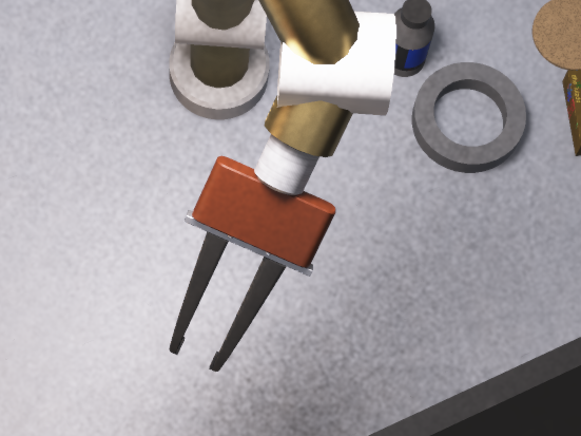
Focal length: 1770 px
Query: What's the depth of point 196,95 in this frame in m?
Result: The depth is 1.82 metres.
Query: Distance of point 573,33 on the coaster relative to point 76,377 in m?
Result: That's roughly 0.64 metres.
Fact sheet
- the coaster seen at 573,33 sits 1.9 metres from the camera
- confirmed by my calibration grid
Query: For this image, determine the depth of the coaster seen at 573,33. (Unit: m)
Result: 1.9 metres from the camera.
